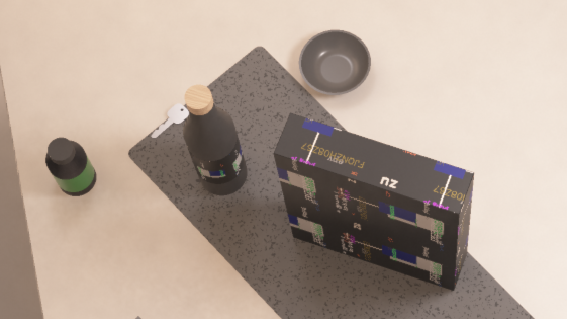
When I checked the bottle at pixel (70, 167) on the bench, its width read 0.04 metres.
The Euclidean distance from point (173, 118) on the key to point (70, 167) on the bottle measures 0.13 metres.
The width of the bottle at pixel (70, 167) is 0.04 metres.
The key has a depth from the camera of 1.63 metres.
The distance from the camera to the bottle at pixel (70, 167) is 1.54 metres.
